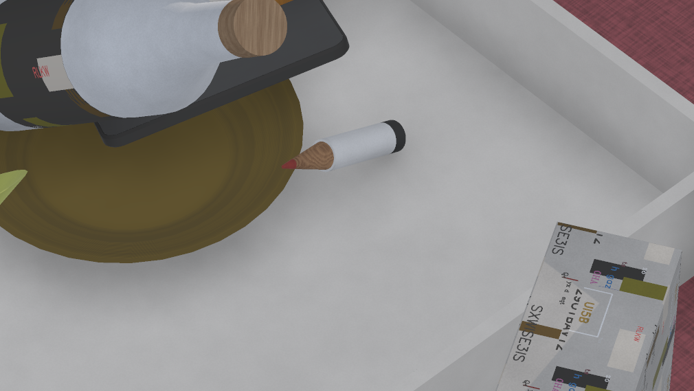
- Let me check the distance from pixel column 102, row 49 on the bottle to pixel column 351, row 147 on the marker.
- 0.2 m
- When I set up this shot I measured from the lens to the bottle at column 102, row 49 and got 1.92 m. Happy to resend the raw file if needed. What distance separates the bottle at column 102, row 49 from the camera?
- 1.92 m
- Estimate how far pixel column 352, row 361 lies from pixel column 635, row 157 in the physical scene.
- 0.22 m
